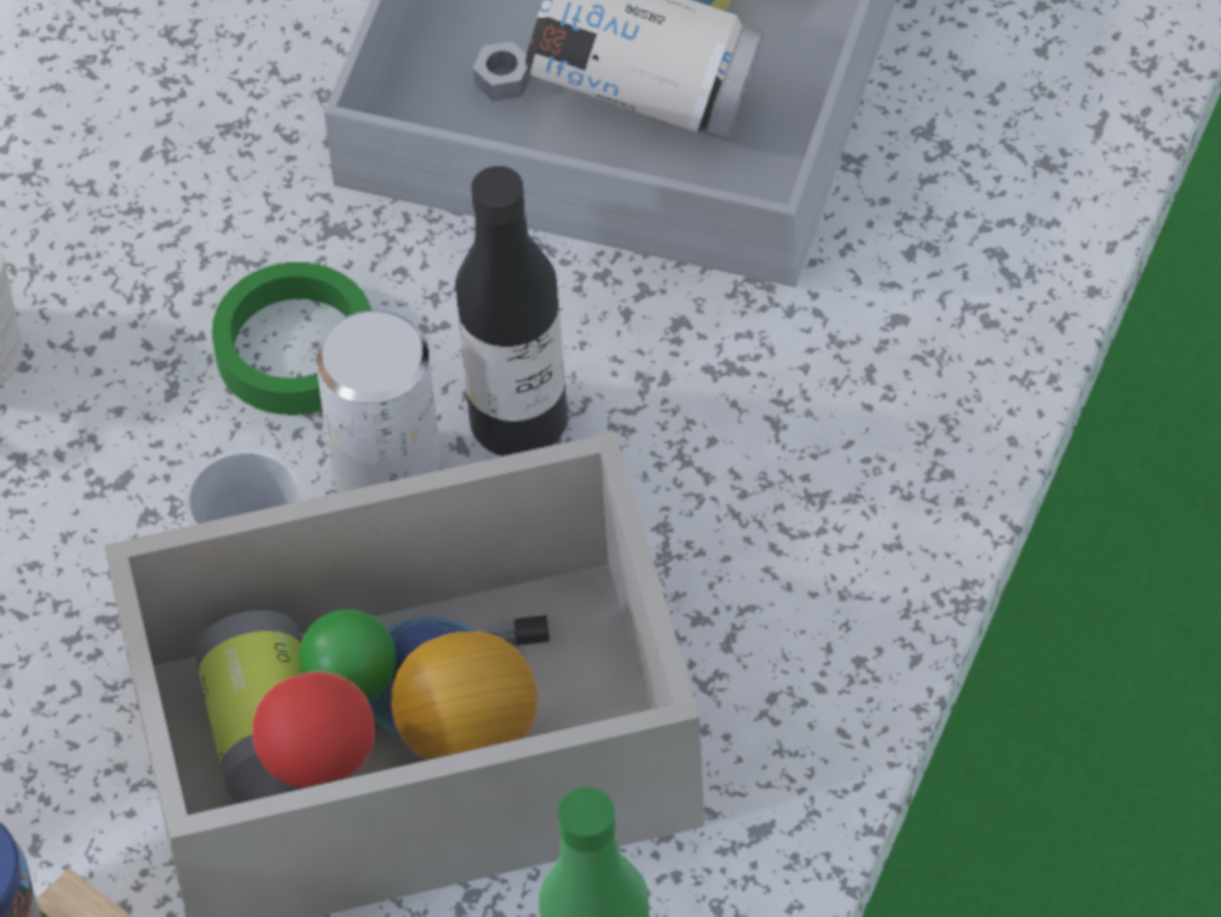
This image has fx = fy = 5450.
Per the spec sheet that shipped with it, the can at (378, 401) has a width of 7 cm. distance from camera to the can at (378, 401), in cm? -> 342 cm
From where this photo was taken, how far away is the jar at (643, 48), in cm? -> 363 cm
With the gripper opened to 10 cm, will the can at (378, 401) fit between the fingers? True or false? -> true
